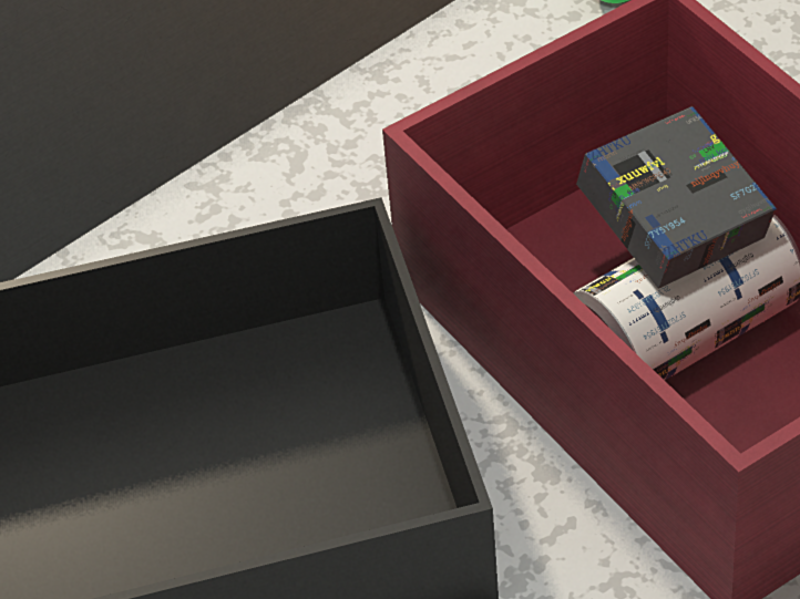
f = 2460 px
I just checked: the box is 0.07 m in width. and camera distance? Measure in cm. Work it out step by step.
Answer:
Physical size = 7.0 cm (from the question)
Endpoints: (620, 238), (729, 153)
Size in the image = √((729 − 620)² + (238 − 153)²) = 138 px
Distance = focal length × physical size / size in the image = 2460 × 7.0 / 138 = 124.8 cm
